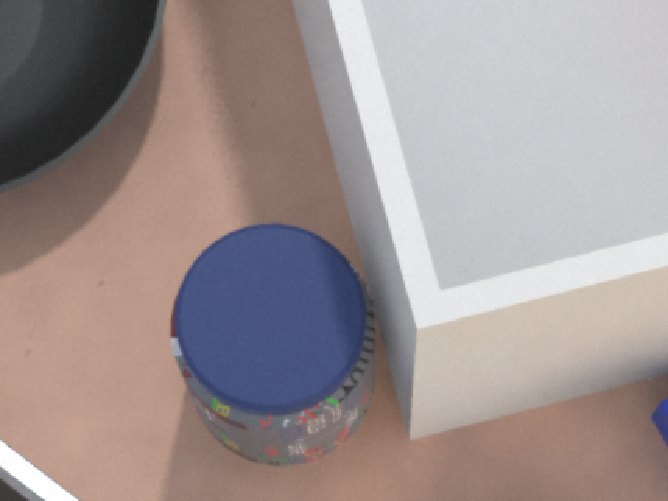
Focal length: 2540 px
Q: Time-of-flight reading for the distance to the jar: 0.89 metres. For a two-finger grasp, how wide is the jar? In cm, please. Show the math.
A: Distance = 89.0 cm (from the question)
Edges: (173, 344), (374, 344)
Apparent size = 374 - 173 = 201 px
True size = distance * apparent size / focal length = 89.0 * 201 / 2540 = 7.0 cm
